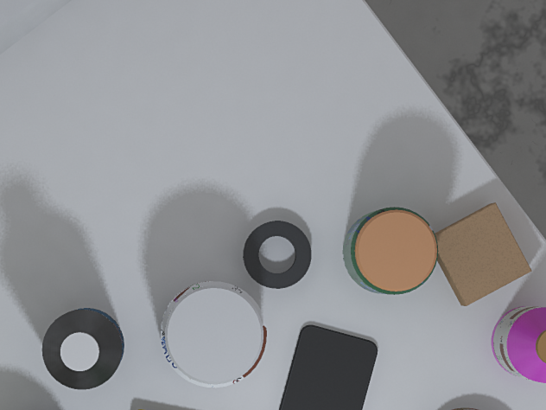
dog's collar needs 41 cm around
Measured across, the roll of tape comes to 6 cm.
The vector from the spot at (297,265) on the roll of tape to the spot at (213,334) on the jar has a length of 15 cm.
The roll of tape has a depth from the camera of 218 cm.
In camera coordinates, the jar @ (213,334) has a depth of 206 cm.
